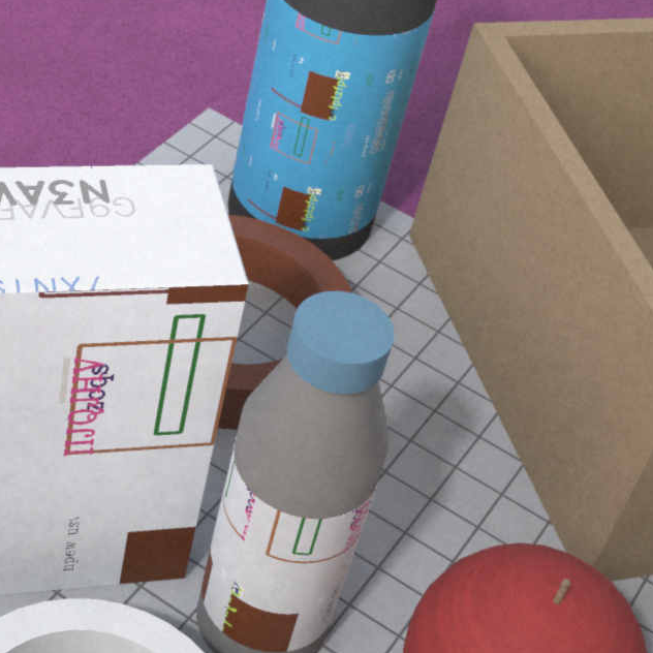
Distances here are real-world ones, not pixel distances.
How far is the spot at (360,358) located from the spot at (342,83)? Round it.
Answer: 21 cm
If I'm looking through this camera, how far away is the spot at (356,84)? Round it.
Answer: 63 cm
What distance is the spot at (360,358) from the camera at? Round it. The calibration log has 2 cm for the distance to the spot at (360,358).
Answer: I think there's been a mix-up: it looks like 45 cm, not 2 cm.
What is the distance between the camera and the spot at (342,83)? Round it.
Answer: 63 cm
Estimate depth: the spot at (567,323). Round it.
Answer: 59 cm
